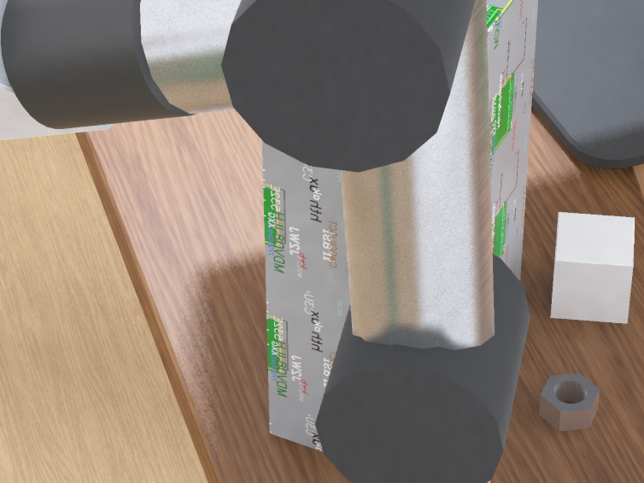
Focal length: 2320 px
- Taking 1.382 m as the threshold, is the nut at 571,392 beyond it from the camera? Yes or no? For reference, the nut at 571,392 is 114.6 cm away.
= no
